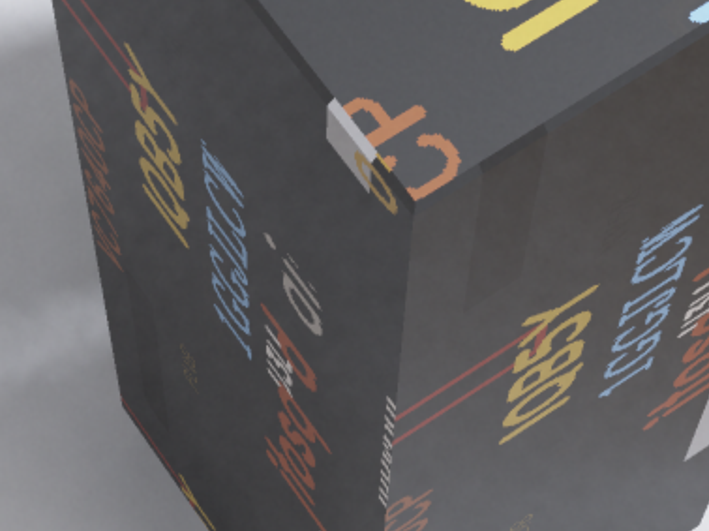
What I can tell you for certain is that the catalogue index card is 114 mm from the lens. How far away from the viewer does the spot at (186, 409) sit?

374 mm

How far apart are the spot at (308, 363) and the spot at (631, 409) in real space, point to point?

57 mm

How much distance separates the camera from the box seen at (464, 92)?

228 mm

